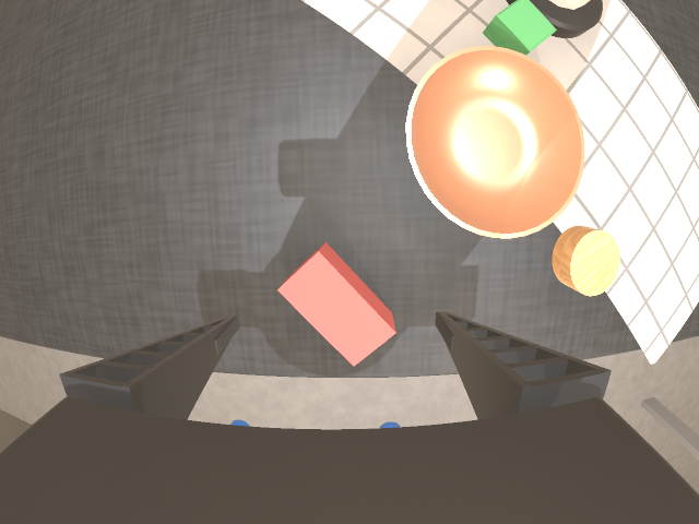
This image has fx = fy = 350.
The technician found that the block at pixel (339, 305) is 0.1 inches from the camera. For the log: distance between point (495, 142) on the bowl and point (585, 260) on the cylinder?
Around 4.1 inches
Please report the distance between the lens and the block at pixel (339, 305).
About 8.1 inches, going by the photo. Is 0.1 inches a typo?
